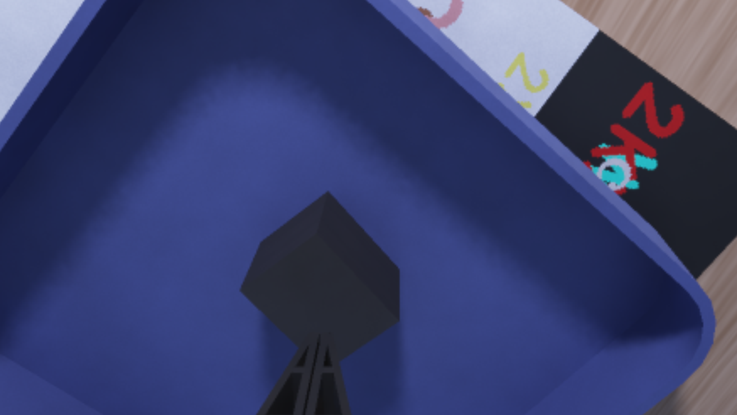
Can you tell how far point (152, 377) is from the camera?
roughly 0.276 metres
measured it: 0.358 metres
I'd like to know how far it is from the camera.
0.358 metres
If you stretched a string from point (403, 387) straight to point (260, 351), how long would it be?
roughly 0.078 metres
